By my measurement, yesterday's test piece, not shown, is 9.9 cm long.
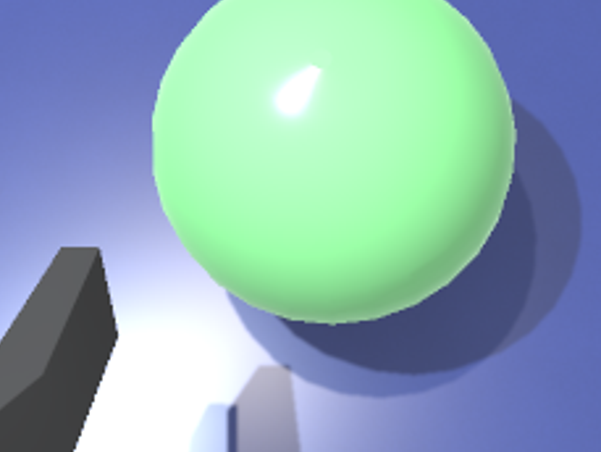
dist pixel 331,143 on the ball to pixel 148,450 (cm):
7.2
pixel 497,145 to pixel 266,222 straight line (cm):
3.5
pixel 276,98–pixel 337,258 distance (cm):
2.3
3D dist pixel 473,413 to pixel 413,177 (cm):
5.6
